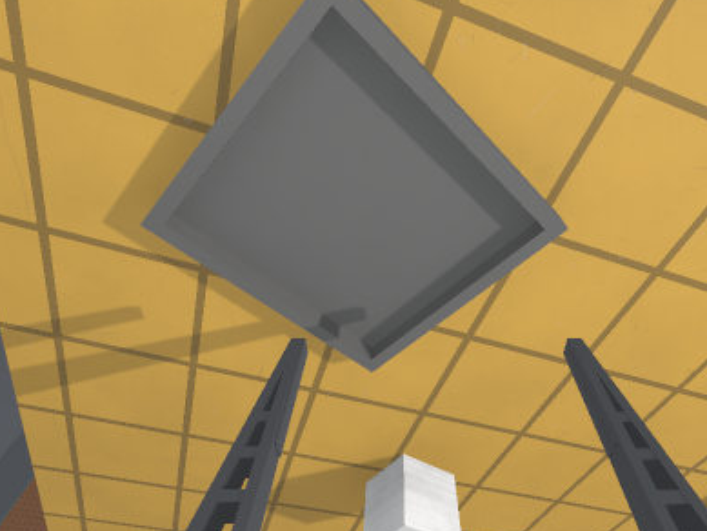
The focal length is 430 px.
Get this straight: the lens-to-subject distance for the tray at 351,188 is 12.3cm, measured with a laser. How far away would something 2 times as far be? 24.6cm
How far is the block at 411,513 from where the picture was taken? about 18cm
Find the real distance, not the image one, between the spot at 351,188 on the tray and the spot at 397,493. about 14.2cm
